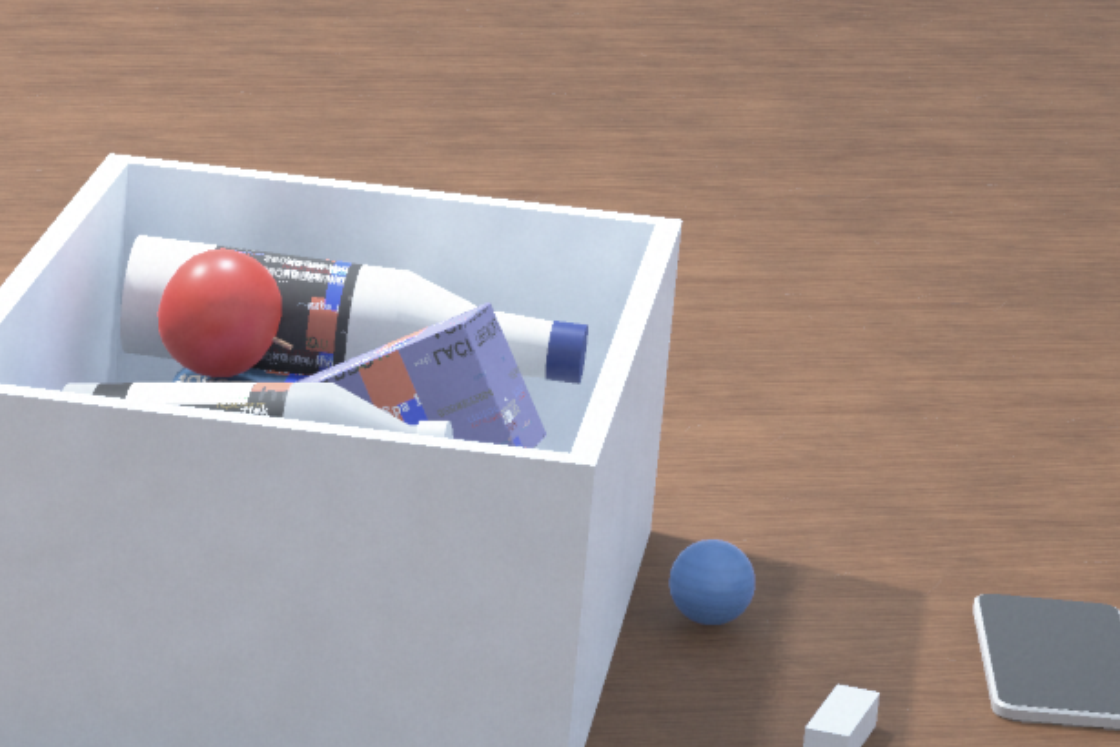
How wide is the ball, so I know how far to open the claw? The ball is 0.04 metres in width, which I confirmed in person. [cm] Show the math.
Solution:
True size = 4.0 cm (your figure)
There's nothing to calculate: the width is 4.0 cm.
